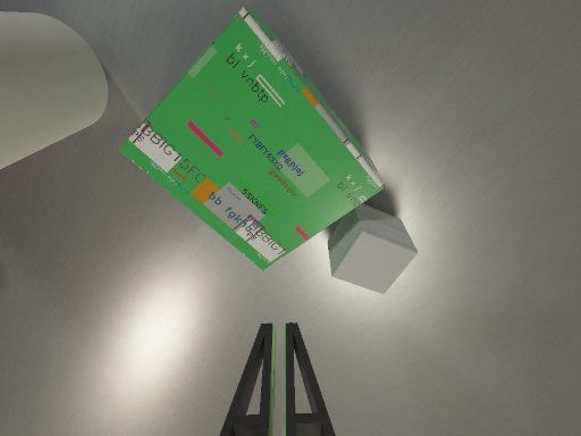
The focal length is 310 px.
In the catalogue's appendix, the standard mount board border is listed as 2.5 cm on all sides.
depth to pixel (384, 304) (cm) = 29.1
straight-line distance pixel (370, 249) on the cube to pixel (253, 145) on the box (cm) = 10.1
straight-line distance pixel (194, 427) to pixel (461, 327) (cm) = 36.5
